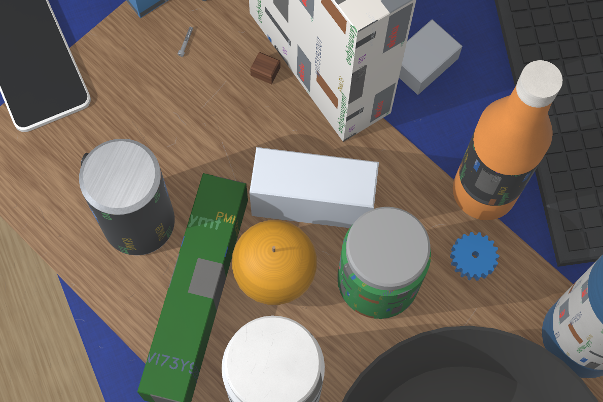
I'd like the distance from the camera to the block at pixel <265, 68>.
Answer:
roughly 0.996 m
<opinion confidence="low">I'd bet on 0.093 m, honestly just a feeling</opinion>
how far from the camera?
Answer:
roughly 0.996 m
